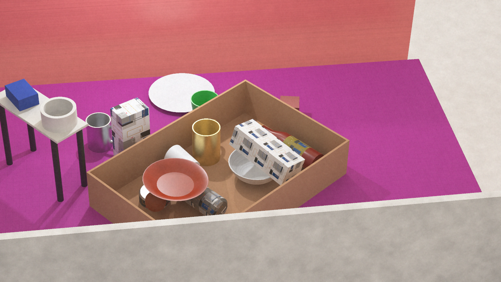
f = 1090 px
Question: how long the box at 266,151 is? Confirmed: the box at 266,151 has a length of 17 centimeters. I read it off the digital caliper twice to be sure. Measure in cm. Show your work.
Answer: Actual size: about 17.0 cm (from the question)
So the length is 17.0 cm.
